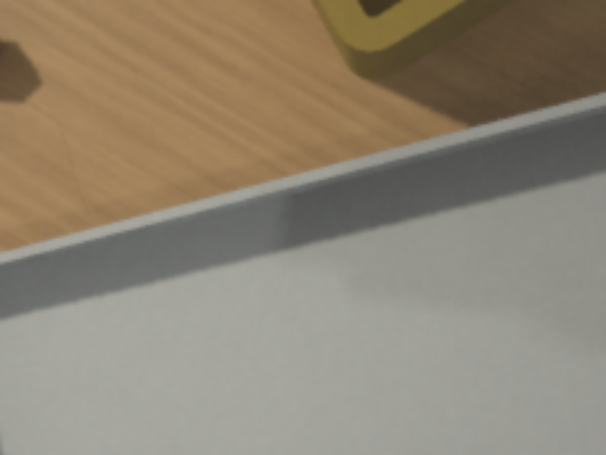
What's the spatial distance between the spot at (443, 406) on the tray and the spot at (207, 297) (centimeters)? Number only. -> 7.3
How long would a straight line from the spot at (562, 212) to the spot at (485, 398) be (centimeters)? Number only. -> 5.3
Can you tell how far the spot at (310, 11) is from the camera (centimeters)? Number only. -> 21.6
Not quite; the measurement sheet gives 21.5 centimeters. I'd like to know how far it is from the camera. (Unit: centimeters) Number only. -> 21.5
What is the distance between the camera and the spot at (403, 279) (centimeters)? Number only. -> 20.8
